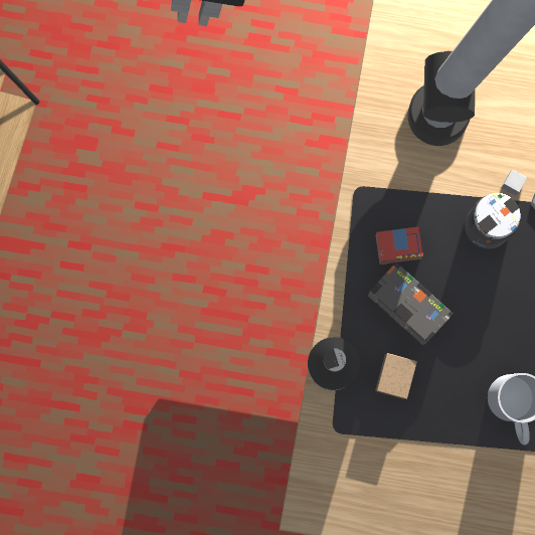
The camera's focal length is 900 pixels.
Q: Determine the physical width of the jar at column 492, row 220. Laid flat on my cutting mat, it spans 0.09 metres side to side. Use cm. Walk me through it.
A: True span: about 9.0 cm (your figure)
So the width is 9.0 cm.
